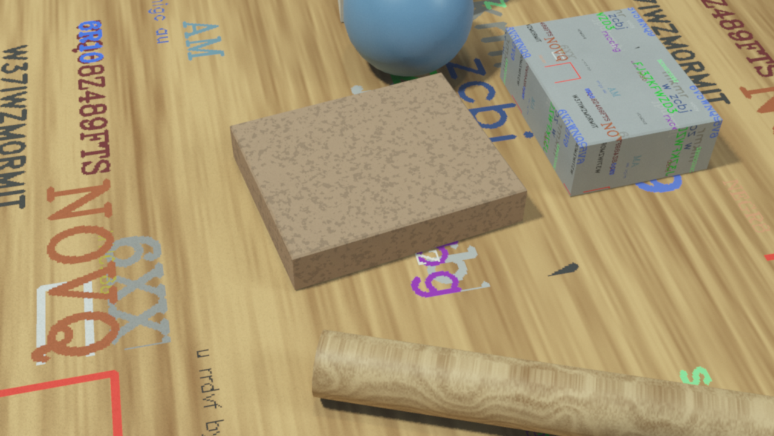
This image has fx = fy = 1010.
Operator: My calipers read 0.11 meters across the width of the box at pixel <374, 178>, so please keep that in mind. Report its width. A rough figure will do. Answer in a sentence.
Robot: The span of the box at pixel <374, 178> from edge to edge is 0.11 meters.
